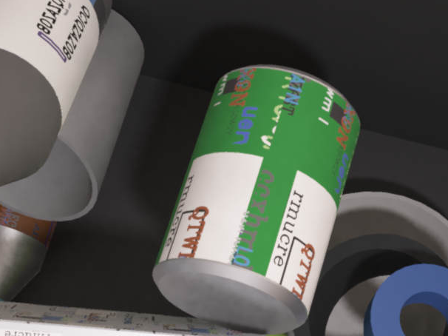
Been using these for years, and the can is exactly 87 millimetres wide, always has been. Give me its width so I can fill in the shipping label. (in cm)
8.7 cm
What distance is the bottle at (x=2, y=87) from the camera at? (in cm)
Approximately 63.8 cm
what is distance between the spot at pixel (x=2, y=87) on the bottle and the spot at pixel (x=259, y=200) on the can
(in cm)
Approximately 15.3 cm
